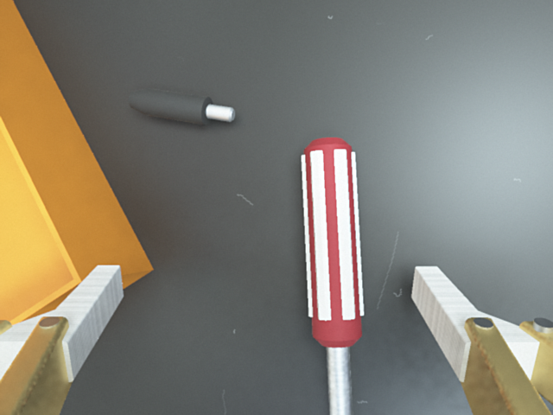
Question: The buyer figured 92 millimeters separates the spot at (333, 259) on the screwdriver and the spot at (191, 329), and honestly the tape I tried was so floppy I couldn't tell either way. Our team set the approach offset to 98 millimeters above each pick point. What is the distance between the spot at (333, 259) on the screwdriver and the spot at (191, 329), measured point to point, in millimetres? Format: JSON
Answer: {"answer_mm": 69}

